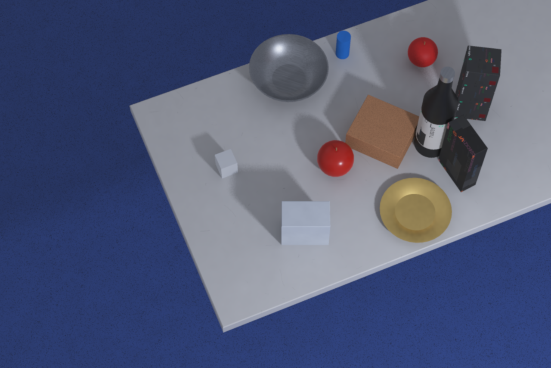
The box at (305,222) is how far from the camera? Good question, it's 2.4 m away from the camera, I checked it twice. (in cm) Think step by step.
Depth = 240.0 cm (given)
So the depth is 240.0 cm.
